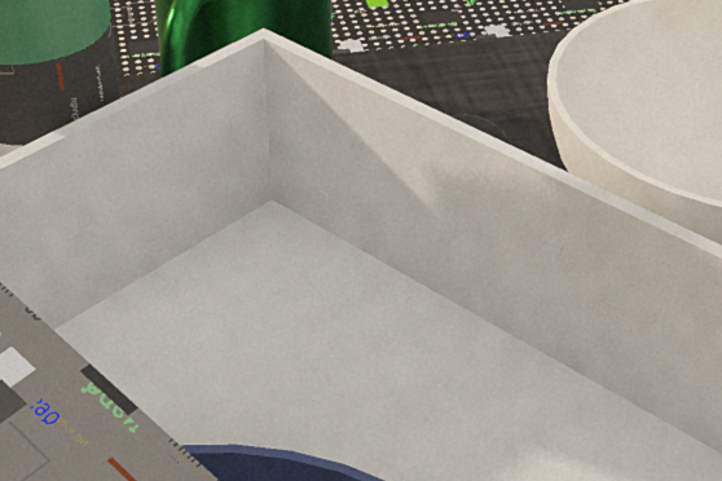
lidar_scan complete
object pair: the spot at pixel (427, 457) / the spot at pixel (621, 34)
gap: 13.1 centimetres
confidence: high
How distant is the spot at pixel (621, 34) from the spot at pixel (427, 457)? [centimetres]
13.1 centimetres

